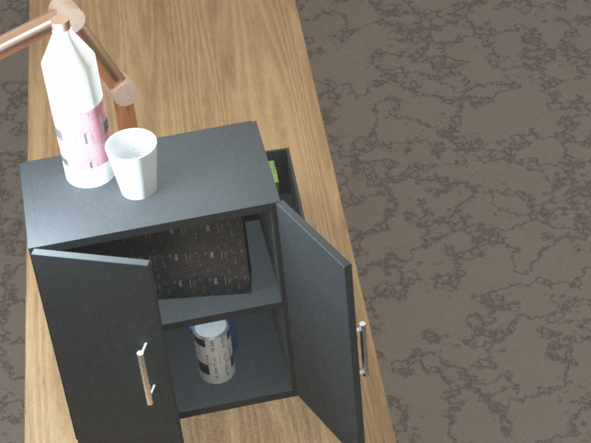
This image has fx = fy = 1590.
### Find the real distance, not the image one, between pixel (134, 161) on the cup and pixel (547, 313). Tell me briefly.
Around 1.68 metres.

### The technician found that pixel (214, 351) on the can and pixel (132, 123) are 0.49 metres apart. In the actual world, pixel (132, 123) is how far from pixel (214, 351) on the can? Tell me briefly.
I get 0.49 metres.

